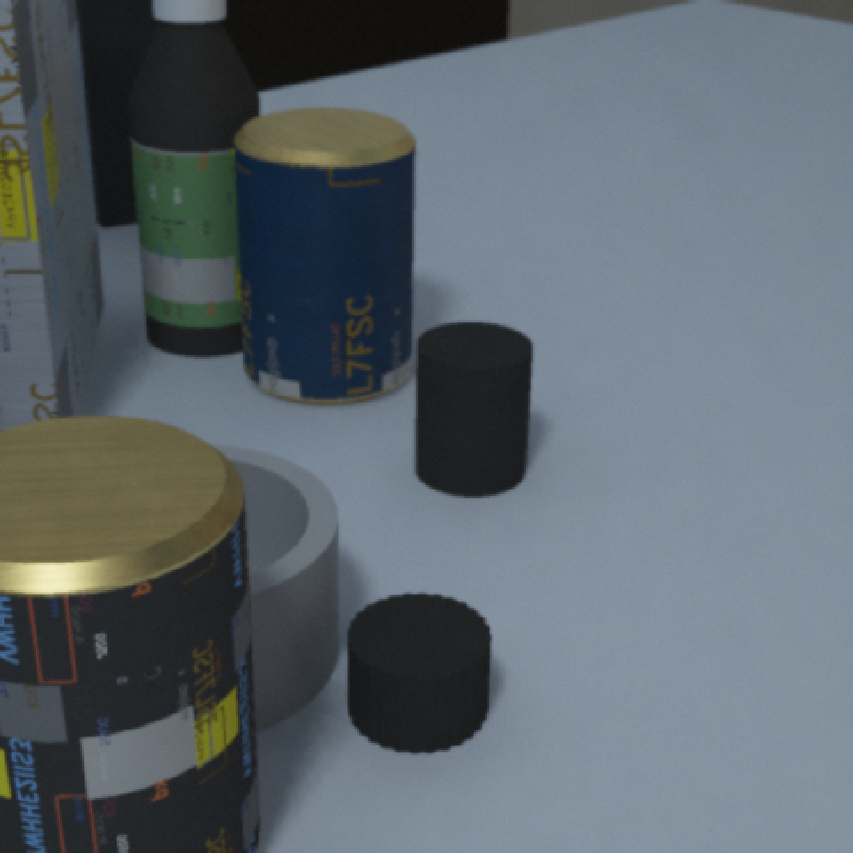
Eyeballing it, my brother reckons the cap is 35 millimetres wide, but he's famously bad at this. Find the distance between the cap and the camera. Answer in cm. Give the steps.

Physical size: about 4.0 cm
Edges: (347, 673), (489, 673)
Size in pixels = 489 - 347 = 142 px
Focal length: about 1400 px
Depth = focal length * physical size / size in pixels = 1400 * 4.0 / 142 = 39.4 cm
